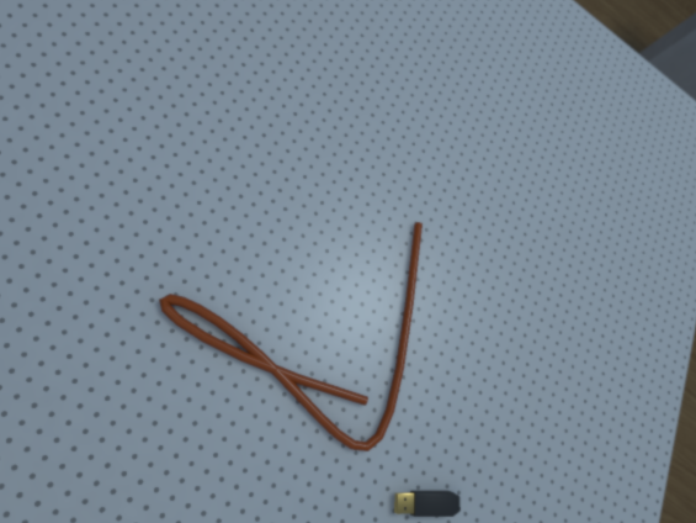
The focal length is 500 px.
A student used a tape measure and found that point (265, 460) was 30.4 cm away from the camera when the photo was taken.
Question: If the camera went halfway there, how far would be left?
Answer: 15.2 cm

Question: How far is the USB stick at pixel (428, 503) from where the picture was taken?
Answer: 32.7 cm

